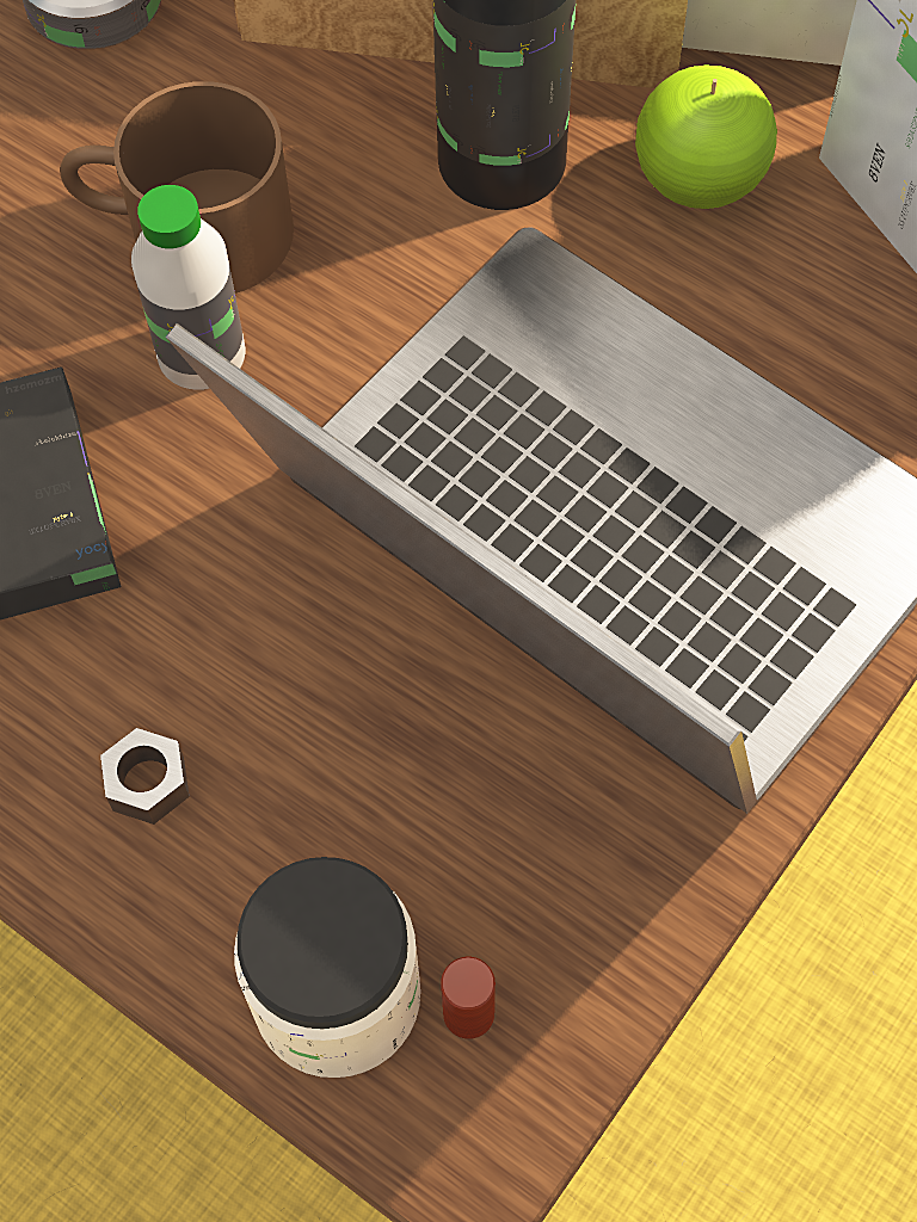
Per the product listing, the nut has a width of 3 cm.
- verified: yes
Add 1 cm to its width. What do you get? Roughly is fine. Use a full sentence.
That comes to 4 cm.
